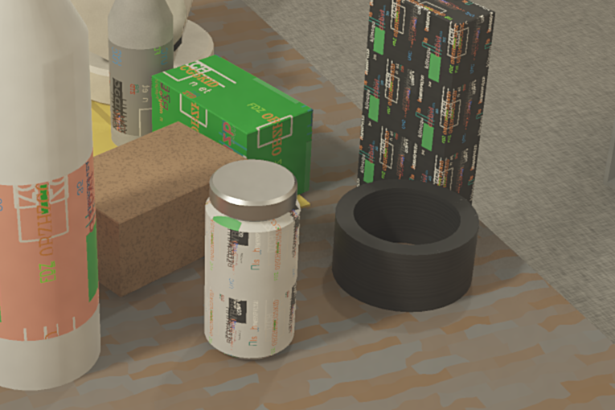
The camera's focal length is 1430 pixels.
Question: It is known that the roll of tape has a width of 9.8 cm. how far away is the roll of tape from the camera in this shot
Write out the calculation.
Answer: Actual span: about 9.8 cm (your figure)
Edges: (334, 241), (475, 250)
Span in pixels = sqrt((475 - 334)^2 + (250 - 241)^2) = 141 px
Depth = focal length * actual span / span in pixels = 1430 * 9.8 / 141 = 99.4 cm
